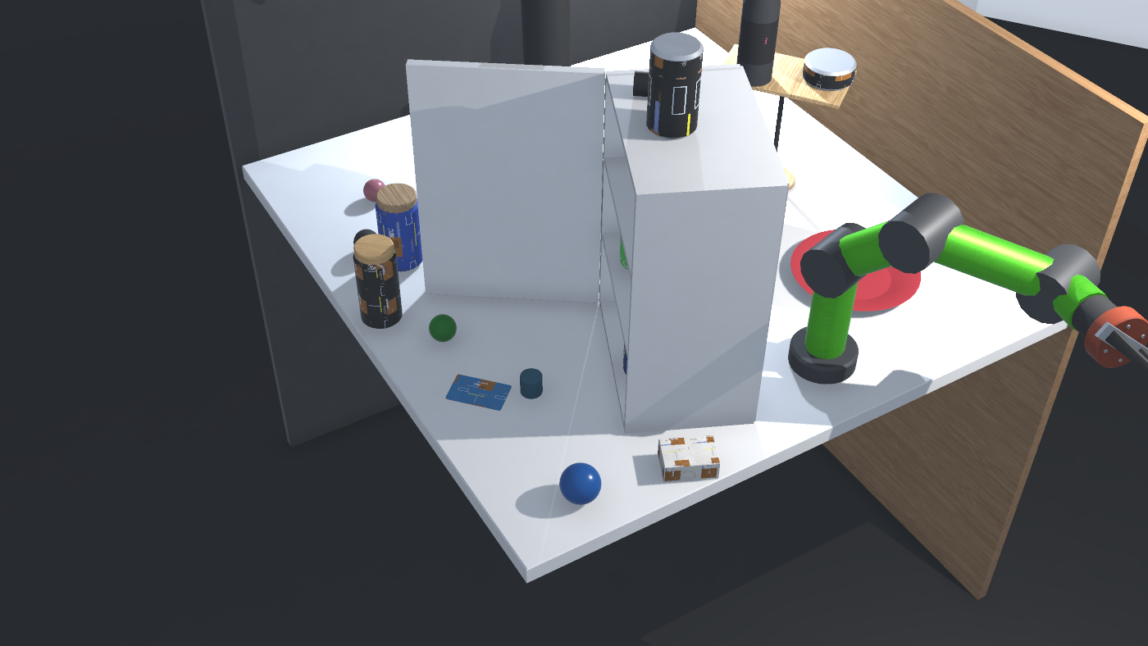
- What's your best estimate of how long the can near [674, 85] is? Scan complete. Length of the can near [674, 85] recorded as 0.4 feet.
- 0.4 feet
